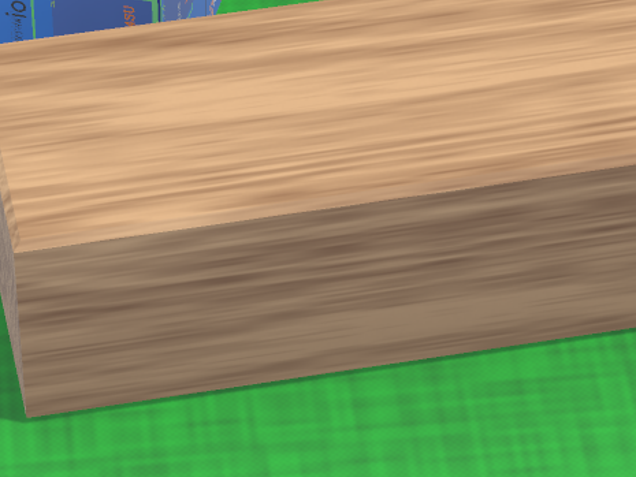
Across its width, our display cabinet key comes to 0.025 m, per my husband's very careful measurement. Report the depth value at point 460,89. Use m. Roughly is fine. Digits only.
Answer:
0.67
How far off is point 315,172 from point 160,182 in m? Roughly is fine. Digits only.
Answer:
0.03
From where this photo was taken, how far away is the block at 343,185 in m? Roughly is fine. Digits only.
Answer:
0.65
